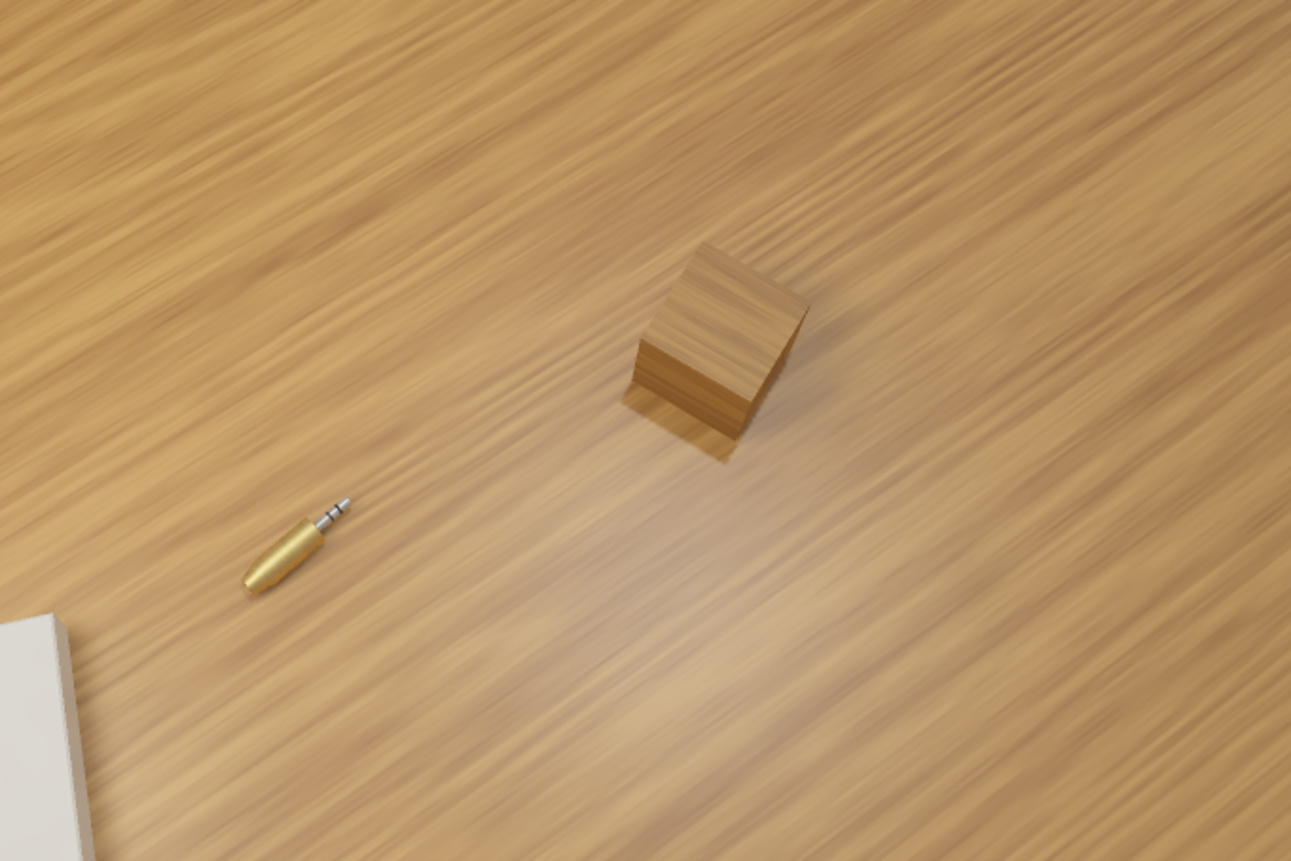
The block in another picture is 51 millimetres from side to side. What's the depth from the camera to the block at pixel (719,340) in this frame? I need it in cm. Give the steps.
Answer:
Actual size ≈ 3.9 cm
Edge pixels: (662, 305), (774, 372)
Size in the image = sqrt((774 - 662)^2 + (372 - 305)^2) = 131 px
Focal length ≈ 1750 px
Distance from the camera = focal length * actual size / size in the image = 1750 * 3.9 / 131 = 52.1 cm
